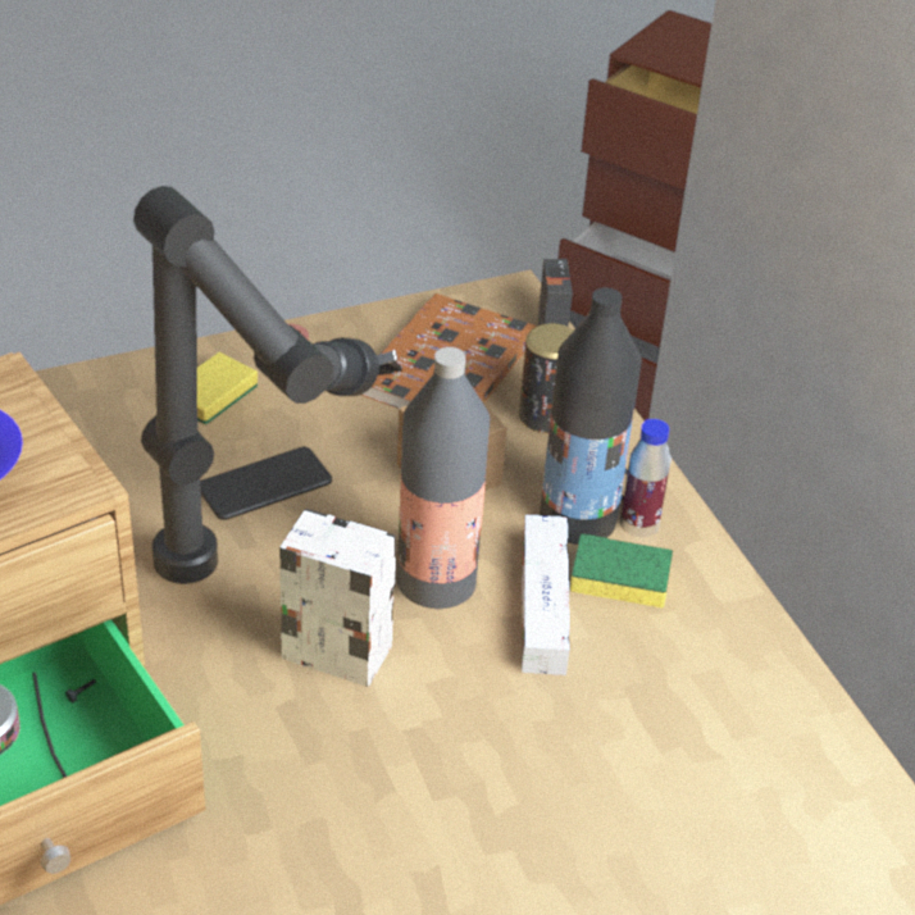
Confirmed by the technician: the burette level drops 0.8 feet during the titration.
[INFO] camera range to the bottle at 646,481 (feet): 6.3
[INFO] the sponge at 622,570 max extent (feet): 0.3
